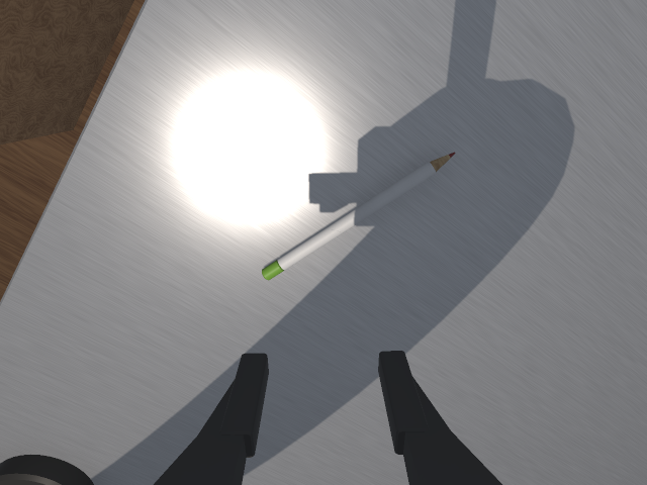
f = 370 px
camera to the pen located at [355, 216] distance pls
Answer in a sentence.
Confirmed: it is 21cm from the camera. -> Along the camera's viewing axis, the pen located at [355, 216] is 21cm out.
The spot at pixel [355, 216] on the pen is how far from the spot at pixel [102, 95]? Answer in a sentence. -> The straight-line distance between the spot at pixel [355, 216] on the pen and the spot at pixel [102, 95] is 14.5cm.
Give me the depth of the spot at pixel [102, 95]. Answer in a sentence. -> Seen from the camera, the spot at pixel [102, 95] lies at a depth of 18.9cm.
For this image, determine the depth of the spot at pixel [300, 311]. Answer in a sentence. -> Measured from the camera, the spot at pixel [300, 311] is 24.4cm away.
